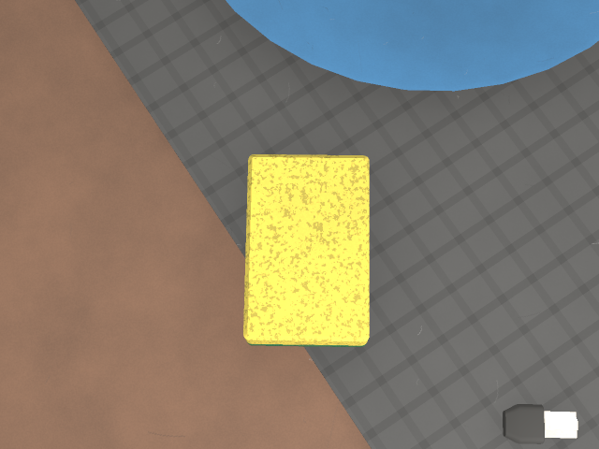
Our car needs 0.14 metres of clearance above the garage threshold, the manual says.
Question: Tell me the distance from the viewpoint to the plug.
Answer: 0.453 metres

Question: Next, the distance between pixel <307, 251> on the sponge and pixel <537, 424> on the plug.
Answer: 0.13 metres

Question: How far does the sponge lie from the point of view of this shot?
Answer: 0.458 metres

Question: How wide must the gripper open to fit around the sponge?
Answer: 0.056 metres

